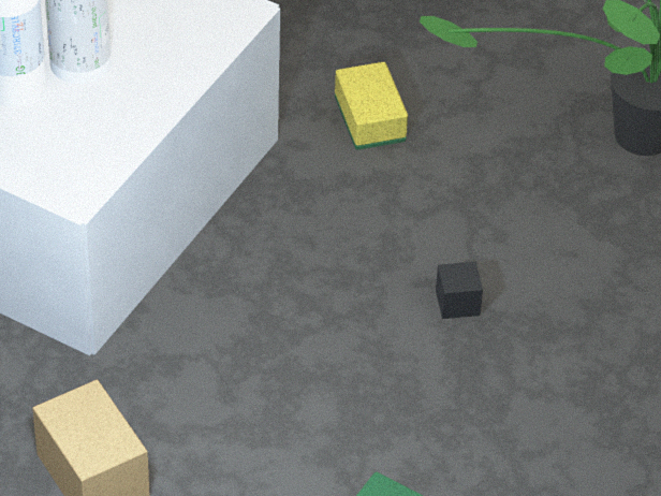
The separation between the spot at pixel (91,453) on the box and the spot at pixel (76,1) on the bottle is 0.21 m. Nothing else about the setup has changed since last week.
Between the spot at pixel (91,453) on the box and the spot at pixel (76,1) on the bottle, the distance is 0.21 m.
